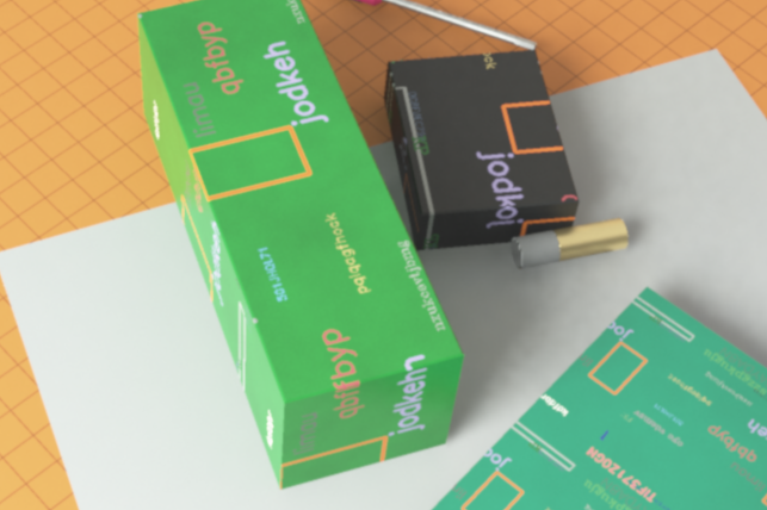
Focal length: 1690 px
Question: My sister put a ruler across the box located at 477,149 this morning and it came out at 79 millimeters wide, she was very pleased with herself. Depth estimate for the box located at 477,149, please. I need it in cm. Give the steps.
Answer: Physical size ≈ 7.9 cm, as given
Edge pixels: (398, 162), (557, 129)
Apparent size = √((557 − 398)² + (162 − 129)²) = 162 px
Depth = focal length × physical size / apparent size = 1690 × 7.9 / 162 = 82.4 cm
